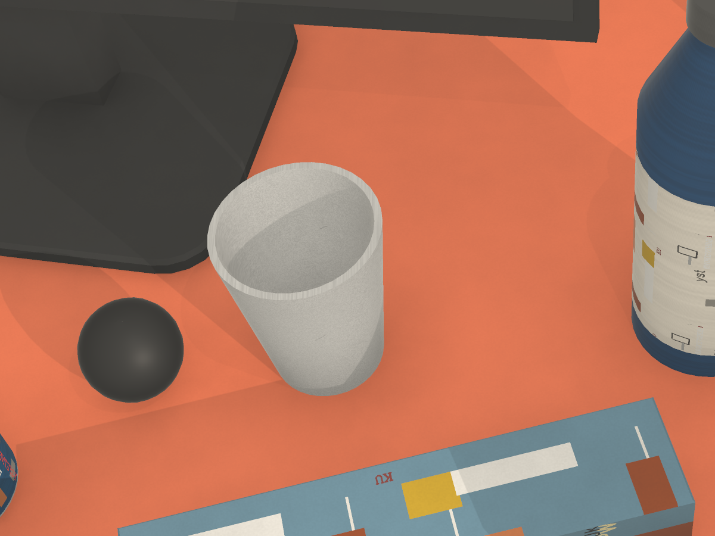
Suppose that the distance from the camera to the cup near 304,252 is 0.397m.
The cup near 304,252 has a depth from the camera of 0.397m.
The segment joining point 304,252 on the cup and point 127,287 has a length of 0.07m.
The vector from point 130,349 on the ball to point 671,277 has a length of 0.153m.
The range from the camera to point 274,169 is 0.375m.
